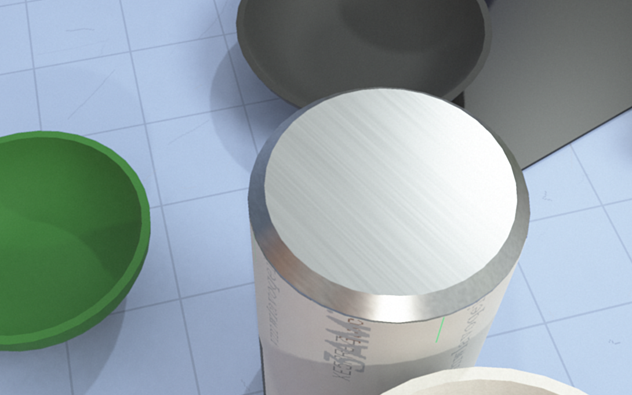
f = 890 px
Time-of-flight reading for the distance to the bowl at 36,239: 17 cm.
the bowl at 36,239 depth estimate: 17 cm.
